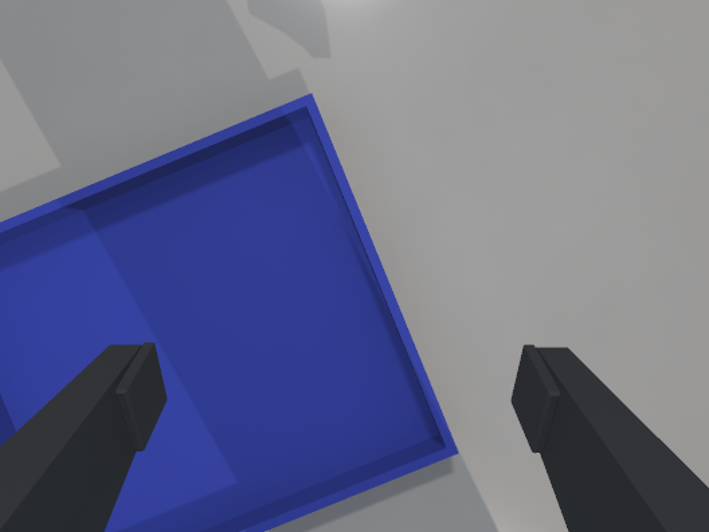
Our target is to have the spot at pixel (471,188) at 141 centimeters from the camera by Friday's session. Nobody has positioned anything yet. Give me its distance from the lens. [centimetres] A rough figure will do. about 23 centimeters
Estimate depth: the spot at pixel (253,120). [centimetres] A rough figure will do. about 21 centimeters
